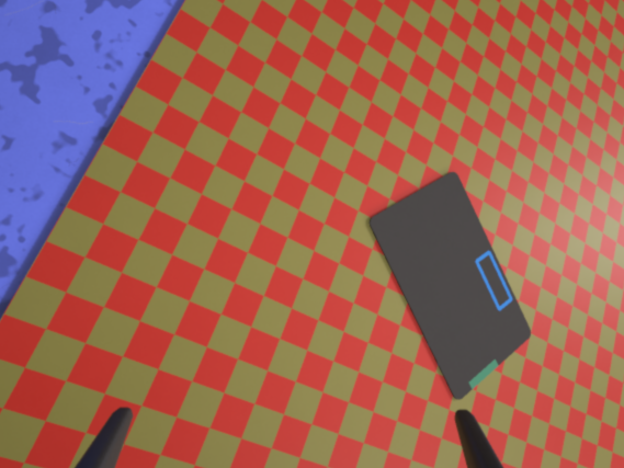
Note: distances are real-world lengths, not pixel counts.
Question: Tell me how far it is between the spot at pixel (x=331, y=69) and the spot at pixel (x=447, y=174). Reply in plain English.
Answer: I get 6.9 centimetres.

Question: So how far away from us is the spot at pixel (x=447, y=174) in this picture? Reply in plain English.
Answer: The spot at pixel (x=447, y=174) sits about 21.5 centimetres away.

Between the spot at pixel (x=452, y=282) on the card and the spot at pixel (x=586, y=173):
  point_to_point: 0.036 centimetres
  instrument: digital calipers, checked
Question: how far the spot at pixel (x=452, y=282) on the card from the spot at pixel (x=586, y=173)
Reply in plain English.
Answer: That 0.036 centimetres doesn't fit this picture. I'd estimate 11.3 centimetres.

